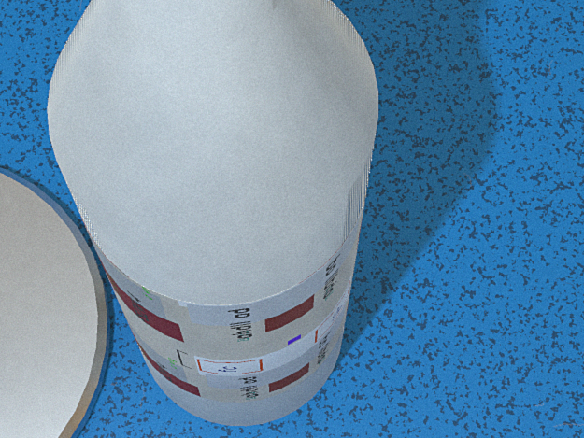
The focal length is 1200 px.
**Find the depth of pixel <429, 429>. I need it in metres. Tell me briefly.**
0.434 metres, roughly.

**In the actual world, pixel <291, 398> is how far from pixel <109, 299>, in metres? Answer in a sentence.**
It's about 0.084 metres.

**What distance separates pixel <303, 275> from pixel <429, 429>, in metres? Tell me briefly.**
Estimated: 0.162 metres.

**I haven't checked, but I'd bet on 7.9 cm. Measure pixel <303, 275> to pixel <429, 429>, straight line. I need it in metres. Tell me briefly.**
Roughly 0.162 metres in a straight line.

